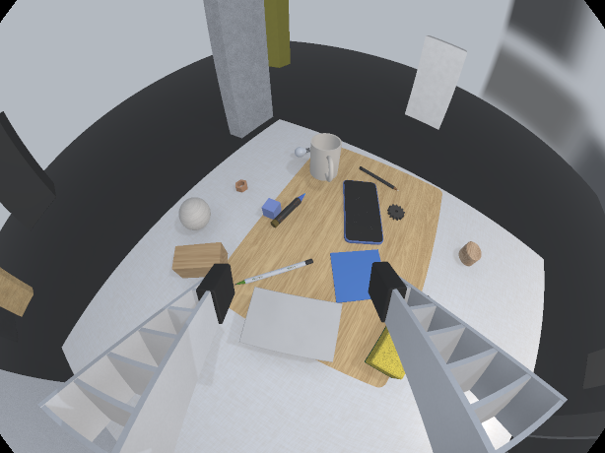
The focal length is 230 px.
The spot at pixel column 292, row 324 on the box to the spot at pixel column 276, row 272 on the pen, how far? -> 4.3 inches
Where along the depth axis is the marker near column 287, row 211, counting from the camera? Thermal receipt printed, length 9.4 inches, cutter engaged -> 17.5 inches
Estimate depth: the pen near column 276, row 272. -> 15 inches
